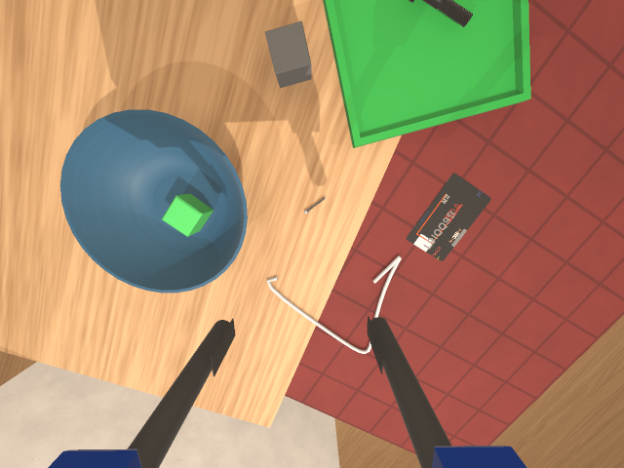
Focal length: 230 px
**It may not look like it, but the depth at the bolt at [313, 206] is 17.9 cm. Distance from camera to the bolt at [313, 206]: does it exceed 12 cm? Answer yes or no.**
yes

